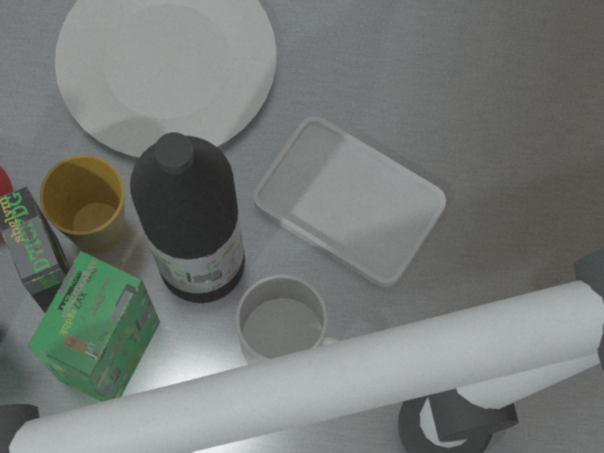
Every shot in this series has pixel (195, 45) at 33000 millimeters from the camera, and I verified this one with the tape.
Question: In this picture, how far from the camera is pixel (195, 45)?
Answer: Roughly 1388 millimeters. The 33000 millimeters figure must have the wrong number or unit.

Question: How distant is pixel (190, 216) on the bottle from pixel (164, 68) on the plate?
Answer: 351 millimeters

